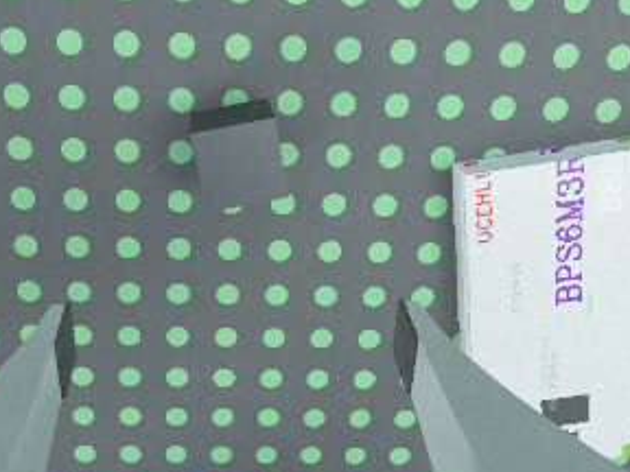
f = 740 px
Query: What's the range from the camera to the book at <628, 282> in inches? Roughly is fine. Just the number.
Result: 11
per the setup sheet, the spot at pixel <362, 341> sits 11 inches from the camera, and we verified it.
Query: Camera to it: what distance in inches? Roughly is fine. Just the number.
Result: 11
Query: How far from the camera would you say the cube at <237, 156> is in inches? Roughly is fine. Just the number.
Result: 9
